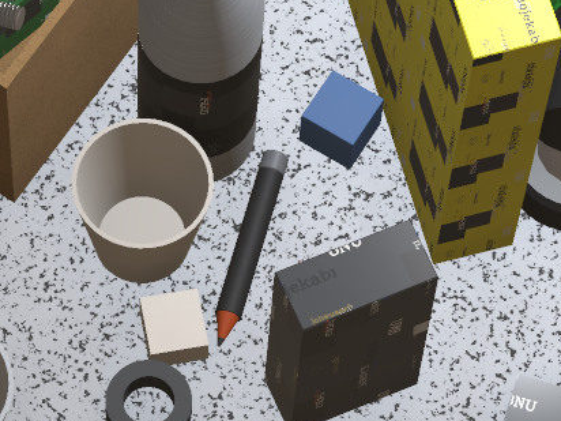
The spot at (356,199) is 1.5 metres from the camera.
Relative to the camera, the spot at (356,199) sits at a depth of 1.5 metres.
